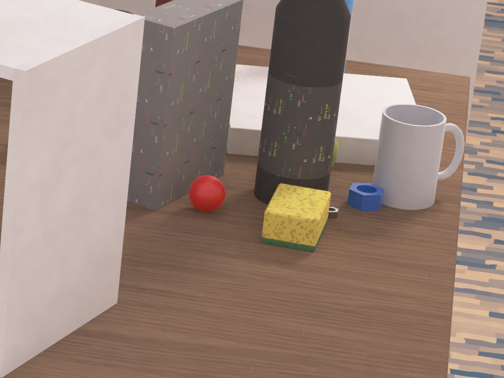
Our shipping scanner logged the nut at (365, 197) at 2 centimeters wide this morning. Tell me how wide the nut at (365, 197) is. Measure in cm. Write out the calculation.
True size ≈ 2.0 cm (your figure)
No estimate is needed, so the answer is 2.0 cm.
